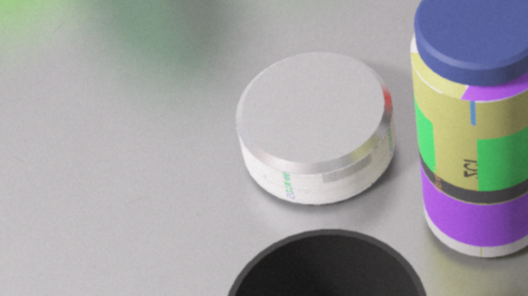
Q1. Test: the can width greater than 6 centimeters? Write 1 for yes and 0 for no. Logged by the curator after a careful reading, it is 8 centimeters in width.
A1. 1

